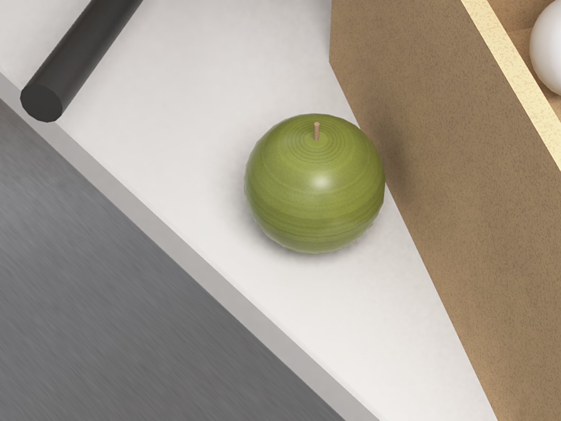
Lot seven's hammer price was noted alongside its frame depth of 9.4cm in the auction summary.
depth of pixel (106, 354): 151cm
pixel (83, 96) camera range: 73.2cm
